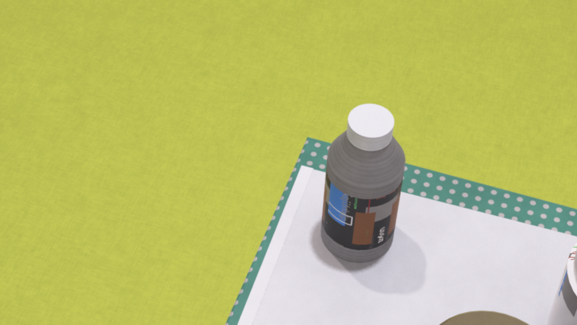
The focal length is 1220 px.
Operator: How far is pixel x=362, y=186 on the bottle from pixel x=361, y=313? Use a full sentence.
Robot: As the crow flies, pixel x=362, y=186 on the bottle to pixel x=361, y=313 is 94 millimetres.
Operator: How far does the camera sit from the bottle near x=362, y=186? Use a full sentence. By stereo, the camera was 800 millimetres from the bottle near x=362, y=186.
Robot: Along the camera's viewing axis, the bottle near x=362, y=186 is 800 millimetres out.
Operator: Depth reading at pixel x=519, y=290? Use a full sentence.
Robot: Seen from the camera, pixel x=519, y=290 lies at a depth of 851 millimetres.
